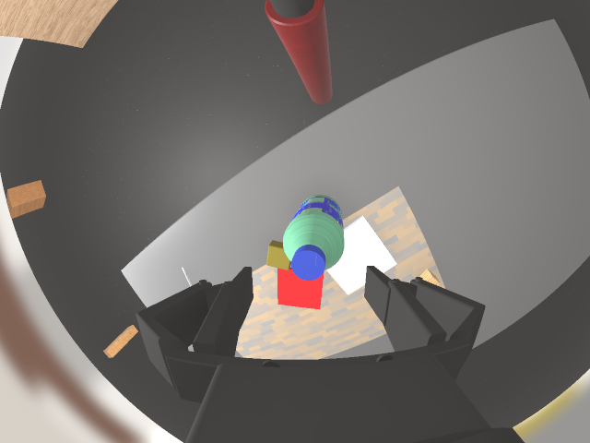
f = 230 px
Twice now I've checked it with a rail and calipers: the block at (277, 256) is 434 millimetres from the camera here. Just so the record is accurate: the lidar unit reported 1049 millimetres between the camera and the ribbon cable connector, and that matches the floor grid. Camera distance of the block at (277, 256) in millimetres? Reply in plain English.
According to the information above, 434 millimetres.

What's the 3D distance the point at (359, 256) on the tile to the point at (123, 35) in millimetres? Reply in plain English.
Straight line: 2129 millimetres.

